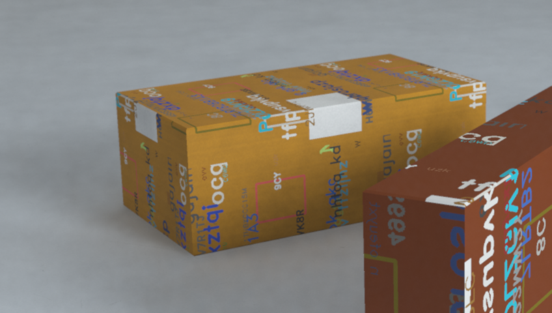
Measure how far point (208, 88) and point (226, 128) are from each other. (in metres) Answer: 0.076
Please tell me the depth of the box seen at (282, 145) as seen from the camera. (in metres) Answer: 0.63
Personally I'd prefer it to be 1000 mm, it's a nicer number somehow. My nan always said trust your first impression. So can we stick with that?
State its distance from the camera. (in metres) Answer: 0.63
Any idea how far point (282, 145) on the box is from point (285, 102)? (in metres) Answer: 0.028
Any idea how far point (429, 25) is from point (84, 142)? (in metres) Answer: 0.453
